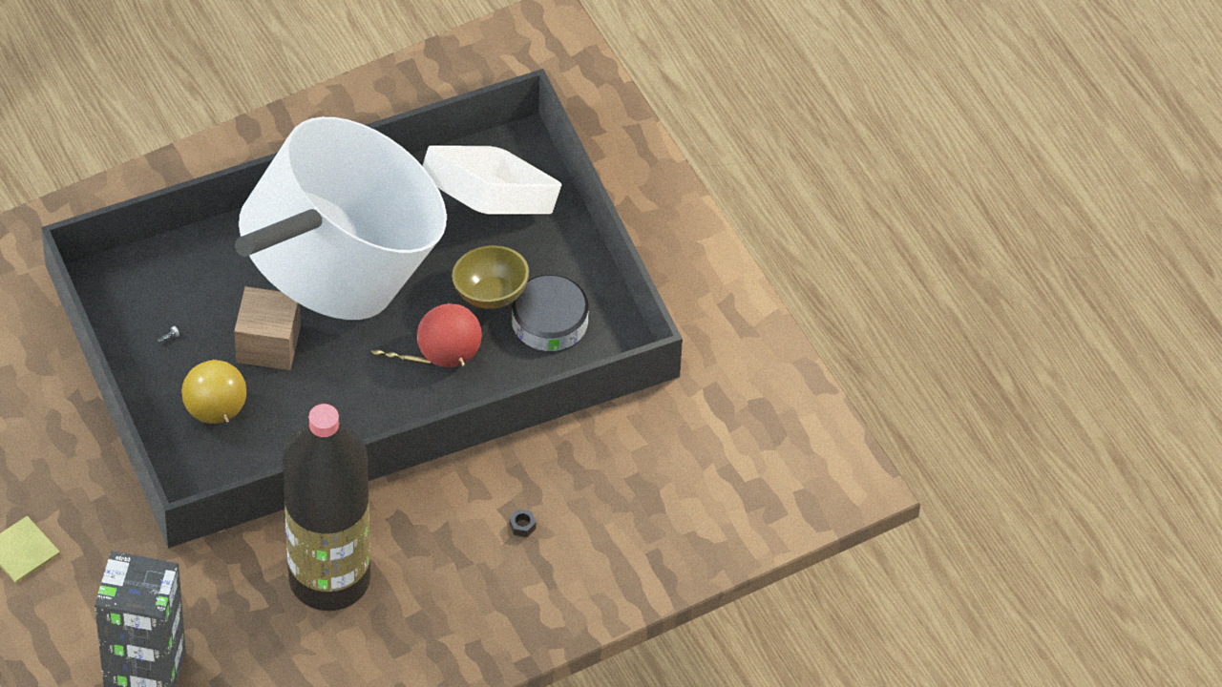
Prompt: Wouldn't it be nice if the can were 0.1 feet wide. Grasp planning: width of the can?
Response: Approximately 0.3 feet

